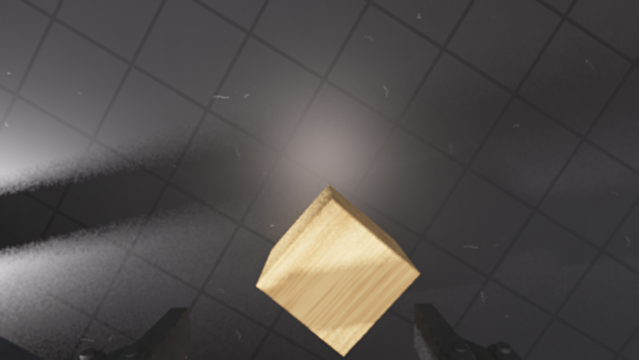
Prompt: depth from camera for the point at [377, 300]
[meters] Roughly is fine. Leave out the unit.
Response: 0.15

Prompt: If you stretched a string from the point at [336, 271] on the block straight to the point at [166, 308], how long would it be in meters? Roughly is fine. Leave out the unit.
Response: 0.13

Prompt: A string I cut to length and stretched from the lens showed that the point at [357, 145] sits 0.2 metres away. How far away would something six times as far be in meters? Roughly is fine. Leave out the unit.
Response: 1.2

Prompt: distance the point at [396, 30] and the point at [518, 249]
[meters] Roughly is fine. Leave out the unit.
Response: 0.15

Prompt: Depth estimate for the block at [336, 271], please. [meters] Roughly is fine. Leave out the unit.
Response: 0.15

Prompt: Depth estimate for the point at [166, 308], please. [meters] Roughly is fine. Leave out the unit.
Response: 0.21

